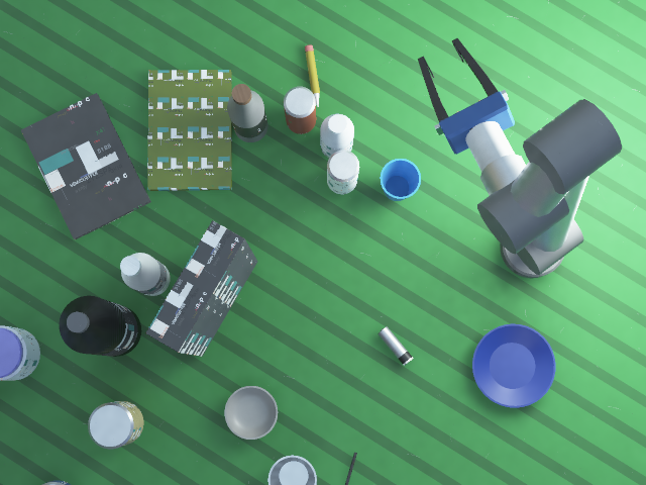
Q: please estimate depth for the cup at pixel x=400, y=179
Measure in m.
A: 1.97 m.
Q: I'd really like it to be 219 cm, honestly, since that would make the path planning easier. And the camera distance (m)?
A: 1.97 m.
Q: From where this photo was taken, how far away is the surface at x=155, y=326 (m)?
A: 1.62 m.
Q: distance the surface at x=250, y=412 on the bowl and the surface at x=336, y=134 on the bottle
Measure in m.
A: 0.49 m.
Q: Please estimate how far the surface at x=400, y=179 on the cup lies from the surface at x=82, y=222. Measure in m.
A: 0.56 m.
